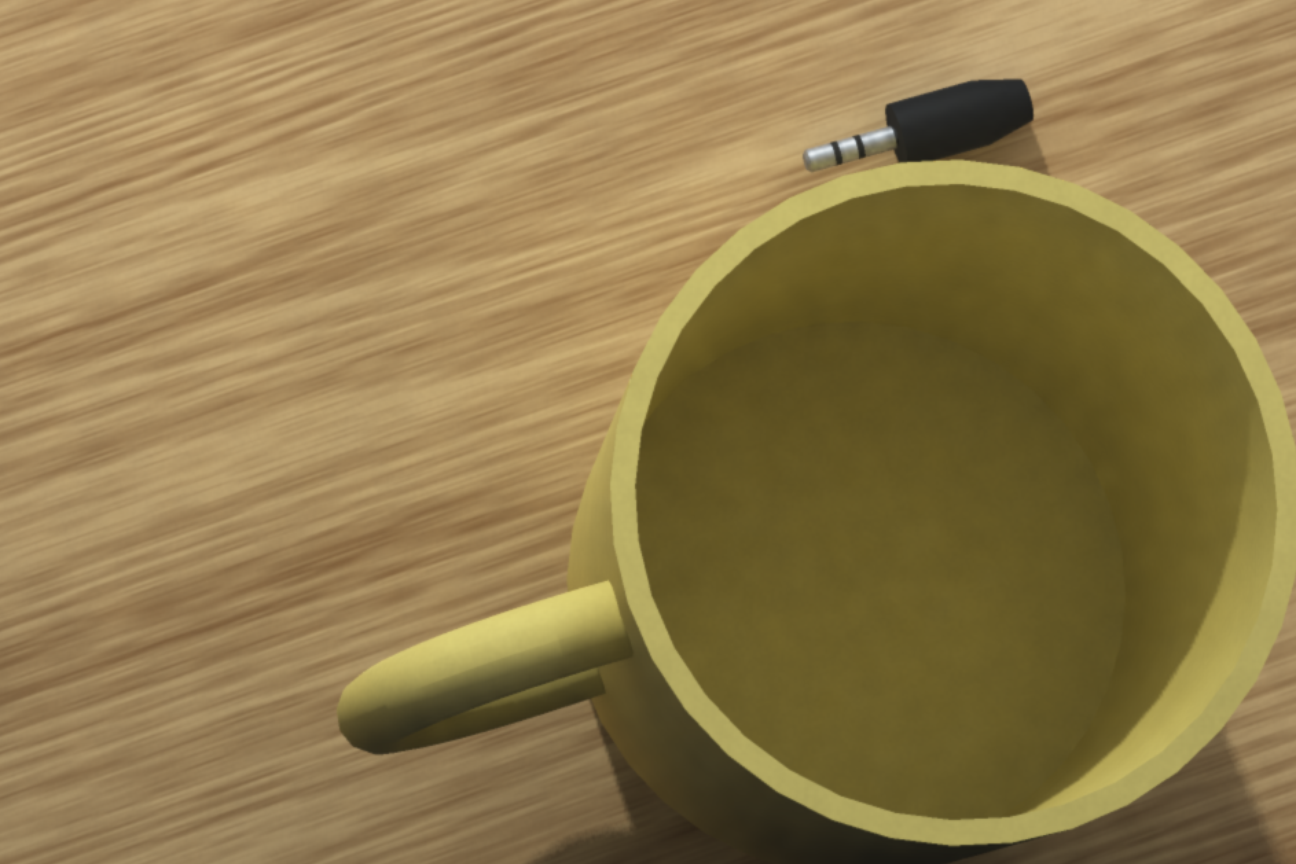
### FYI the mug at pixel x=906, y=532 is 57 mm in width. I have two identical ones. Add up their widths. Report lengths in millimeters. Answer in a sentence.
That would be 114 mm.

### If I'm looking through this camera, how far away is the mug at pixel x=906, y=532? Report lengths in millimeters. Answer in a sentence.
The depth is 415 mm.

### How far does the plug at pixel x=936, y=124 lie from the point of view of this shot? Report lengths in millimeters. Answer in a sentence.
It's 418 mm away.

